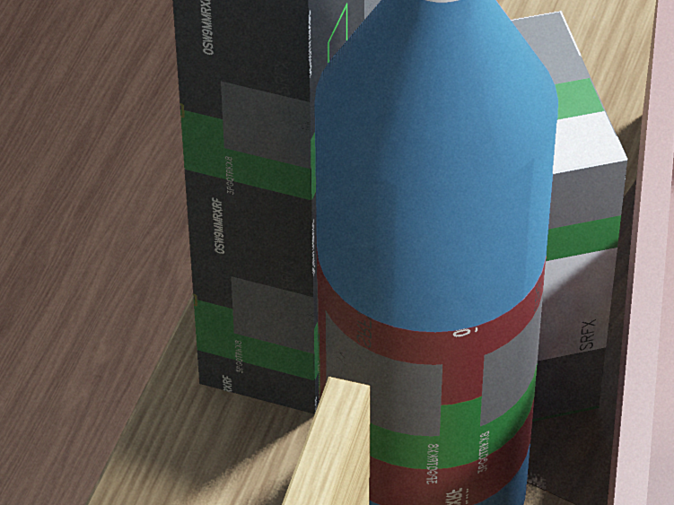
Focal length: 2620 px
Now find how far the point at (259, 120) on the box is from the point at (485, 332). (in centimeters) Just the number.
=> 12.3
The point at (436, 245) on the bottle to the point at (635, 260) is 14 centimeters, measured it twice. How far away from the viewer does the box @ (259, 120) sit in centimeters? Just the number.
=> 104.7
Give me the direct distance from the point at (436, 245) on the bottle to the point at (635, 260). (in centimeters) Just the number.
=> 14
